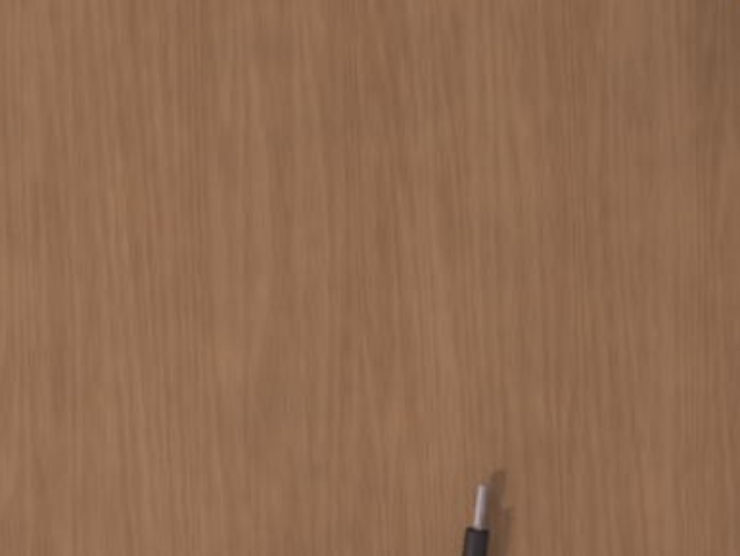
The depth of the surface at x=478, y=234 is 39.3 cm.
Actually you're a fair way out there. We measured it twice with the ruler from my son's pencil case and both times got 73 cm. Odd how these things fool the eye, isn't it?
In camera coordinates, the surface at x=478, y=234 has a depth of 73 cm.
